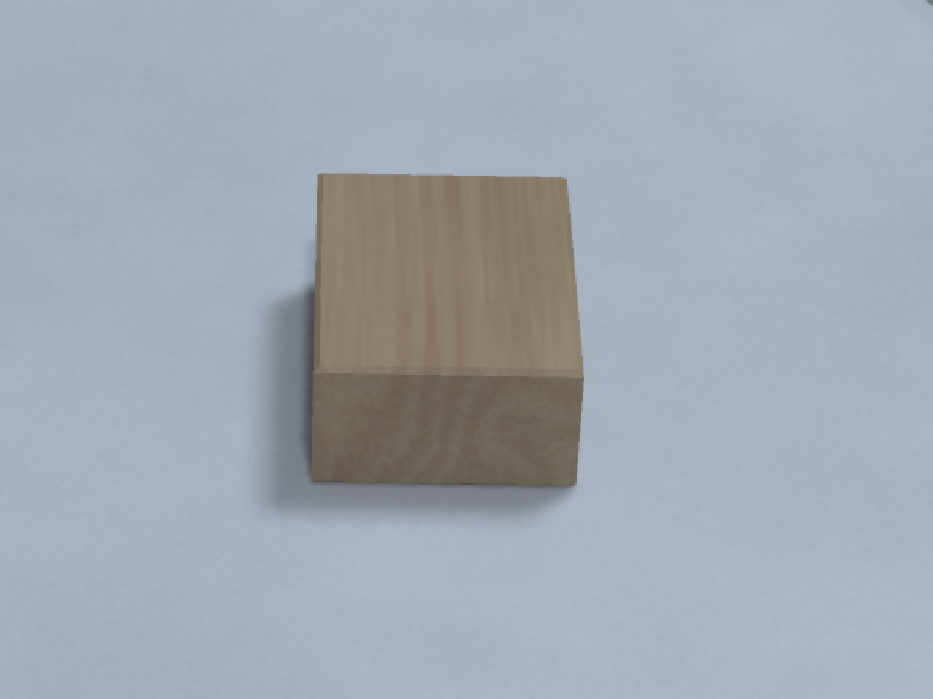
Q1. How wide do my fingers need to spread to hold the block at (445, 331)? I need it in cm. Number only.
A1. 3.3

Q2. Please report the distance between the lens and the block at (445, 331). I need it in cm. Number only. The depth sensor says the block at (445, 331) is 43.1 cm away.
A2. 43.1

